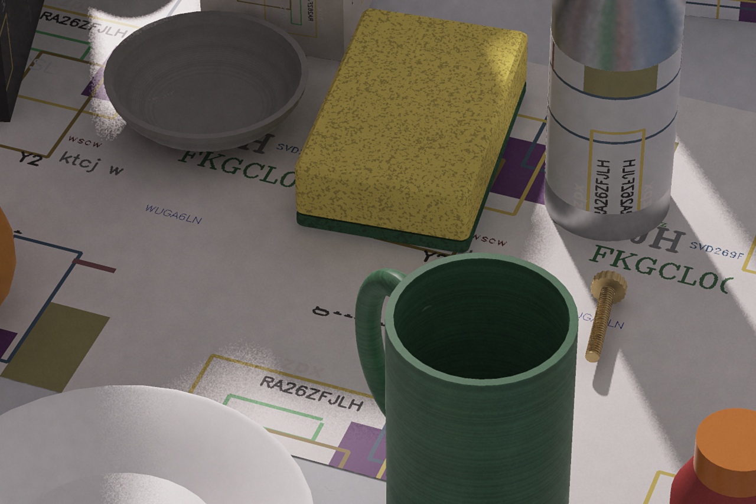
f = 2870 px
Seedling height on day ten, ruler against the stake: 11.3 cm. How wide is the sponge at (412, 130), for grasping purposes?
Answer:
8.3 cm.
